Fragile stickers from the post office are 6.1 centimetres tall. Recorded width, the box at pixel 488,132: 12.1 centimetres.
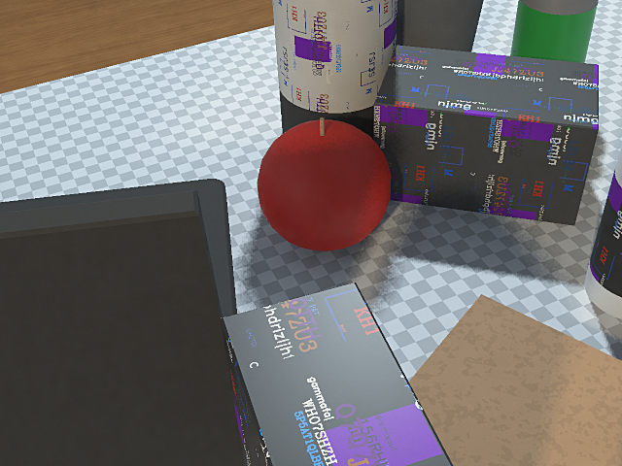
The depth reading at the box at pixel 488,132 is 43.9 centimetres.
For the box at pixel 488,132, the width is 12.1 centimetres.
